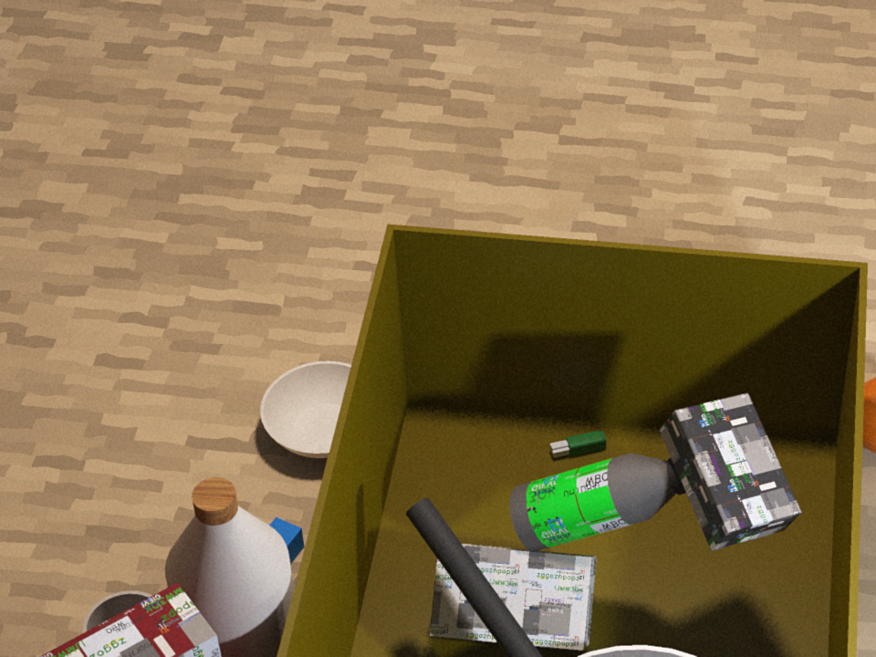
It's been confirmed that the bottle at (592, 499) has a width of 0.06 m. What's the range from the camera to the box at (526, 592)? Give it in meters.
~1.9 m
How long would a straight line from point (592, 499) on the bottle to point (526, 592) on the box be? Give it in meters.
~0.11 m
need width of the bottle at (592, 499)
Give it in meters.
0.06 m
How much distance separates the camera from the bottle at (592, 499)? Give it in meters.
~1.87 m
